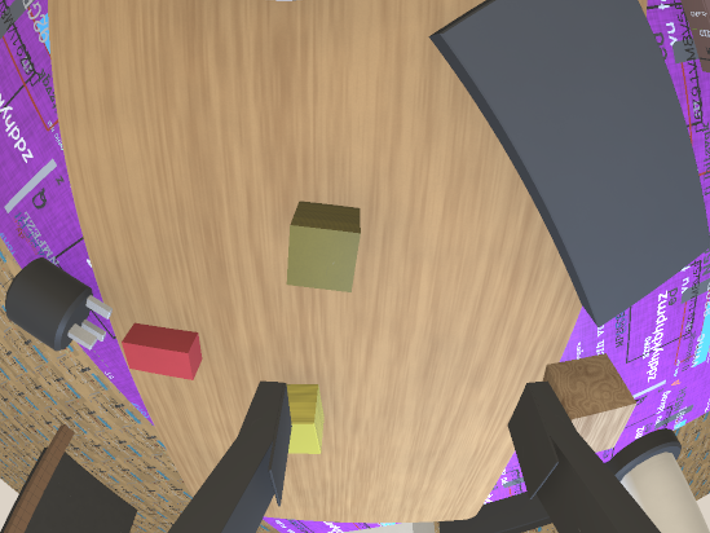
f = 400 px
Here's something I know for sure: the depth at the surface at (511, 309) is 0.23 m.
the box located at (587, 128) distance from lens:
0.15 m
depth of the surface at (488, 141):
0.181 m
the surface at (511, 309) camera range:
0.23 m
